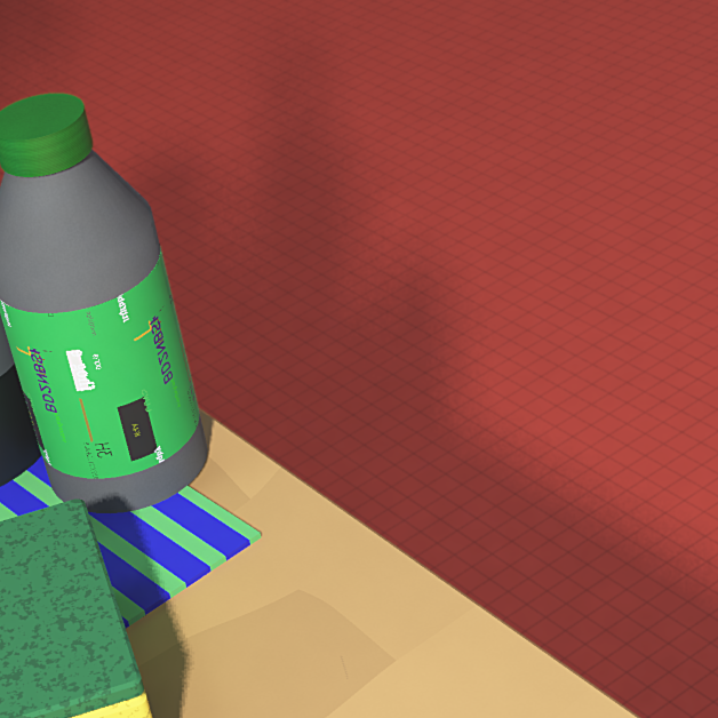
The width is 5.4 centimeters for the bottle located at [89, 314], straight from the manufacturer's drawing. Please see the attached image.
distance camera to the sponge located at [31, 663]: 53.7 centimeters
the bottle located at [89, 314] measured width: 5.4 centimeters
